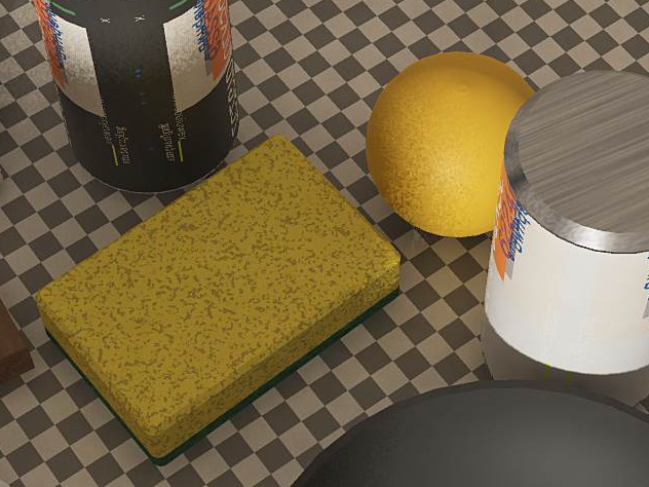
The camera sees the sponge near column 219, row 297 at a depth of 58.4 cm.
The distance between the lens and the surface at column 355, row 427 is 53.7 cm.
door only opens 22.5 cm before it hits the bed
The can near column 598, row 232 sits 48.5 cm from the camera.
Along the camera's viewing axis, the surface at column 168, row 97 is 58.8 cm out.
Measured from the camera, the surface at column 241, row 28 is 68.1 cm away.
